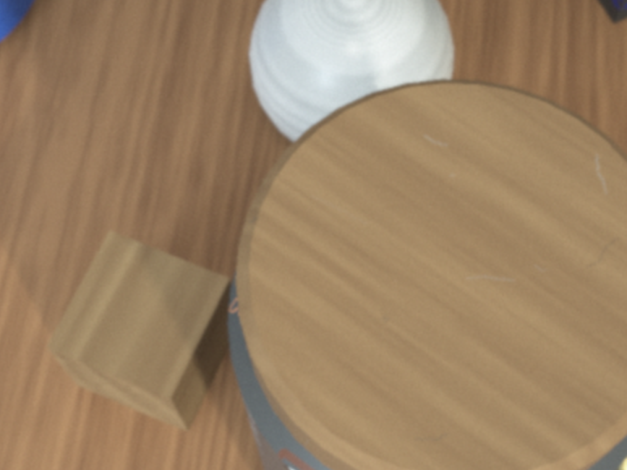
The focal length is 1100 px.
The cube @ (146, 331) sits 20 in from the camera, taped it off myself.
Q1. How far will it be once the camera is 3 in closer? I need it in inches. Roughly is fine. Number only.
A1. 17

